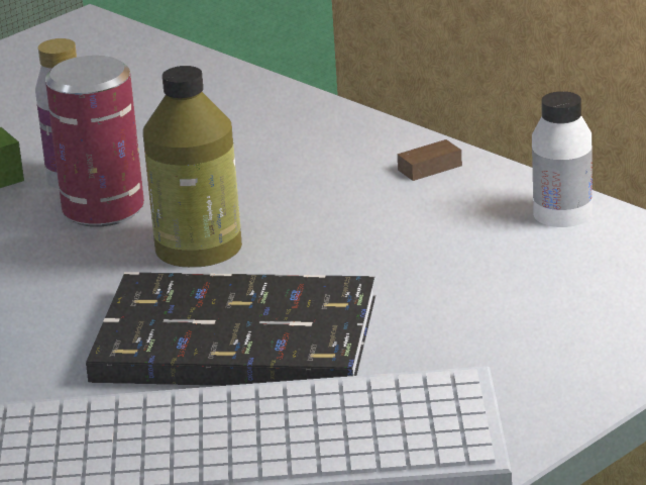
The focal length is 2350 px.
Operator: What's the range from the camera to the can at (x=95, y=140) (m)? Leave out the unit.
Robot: 1.82
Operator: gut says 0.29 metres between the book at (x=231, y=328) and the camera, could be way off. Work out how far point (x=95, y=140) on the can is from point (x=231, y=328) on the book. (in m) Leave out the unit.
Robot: 0.23
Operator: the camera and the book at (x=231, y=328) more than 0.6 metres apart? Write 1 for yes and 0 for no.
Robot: 1
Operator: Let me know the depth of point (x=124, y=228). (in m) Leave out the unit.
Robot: 1.85
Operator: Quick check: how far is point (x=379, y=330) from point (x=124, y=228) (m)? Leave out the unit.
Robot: 0.27
